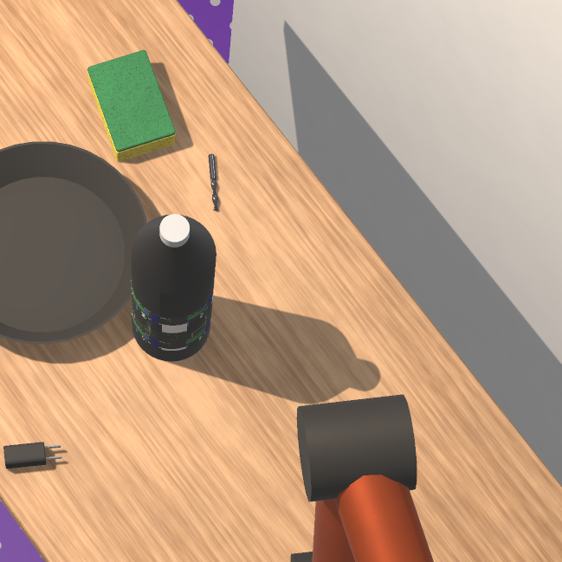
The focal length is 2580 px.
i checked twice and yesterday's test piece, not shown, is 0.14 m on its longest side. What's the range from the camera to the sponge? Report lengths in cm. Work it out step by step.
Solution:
Actual size ≈ 11.4 cm
Endpoints: (115, 59), (148, 152)
Size in the image = √((148 − 115)² + (152 − 59)²) = 99 px
Depth = focal length × actual size / size in the image = 2580 × 11.4 / 99 = 297.1 cm
